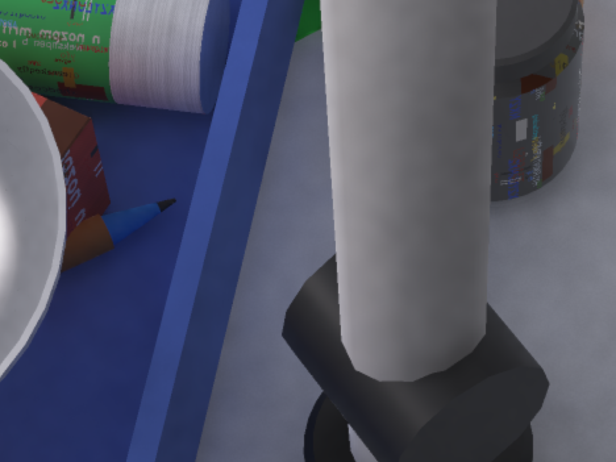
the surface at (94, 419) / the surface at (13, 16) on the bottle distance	18 centimeters
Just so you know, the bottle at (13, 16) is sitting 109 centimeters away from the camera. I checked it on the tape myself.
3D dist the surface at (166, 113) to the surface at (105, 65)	5 centimeters
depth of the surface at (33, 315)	93 centimeters
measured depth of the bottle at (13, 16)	109 centimeters
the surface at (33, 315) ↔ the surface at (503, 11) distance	23 centimeters
